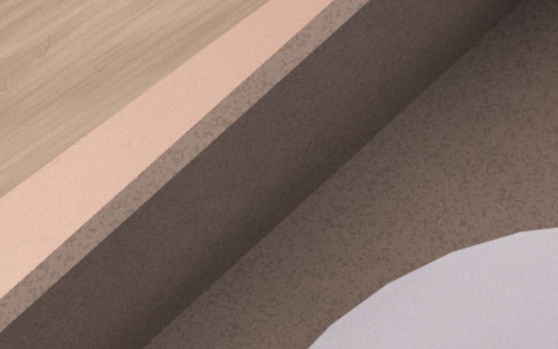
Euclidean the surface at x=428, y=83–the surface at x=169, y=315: 11 cm.
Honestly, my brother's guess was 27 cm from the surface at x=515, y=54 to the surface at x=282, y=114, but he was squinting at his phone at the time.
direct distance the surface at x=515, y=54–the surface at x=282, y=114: 13 cm.
